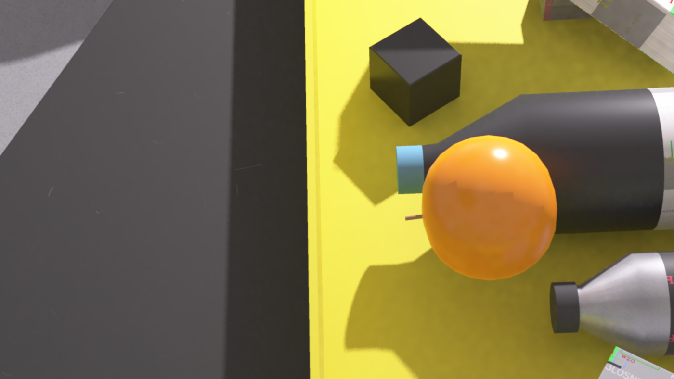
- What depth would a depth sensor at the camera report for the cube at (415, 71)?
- about 88.4 cm
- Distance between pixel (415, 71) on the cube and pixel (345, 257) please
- about 13.3 cm
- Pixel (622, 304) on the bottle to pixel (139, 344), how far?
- about 29.2 cm
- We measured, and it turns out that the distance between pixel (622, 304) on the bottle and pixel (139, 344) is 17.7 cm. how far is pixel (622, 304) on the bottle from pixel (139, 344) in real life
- 17.7 cm
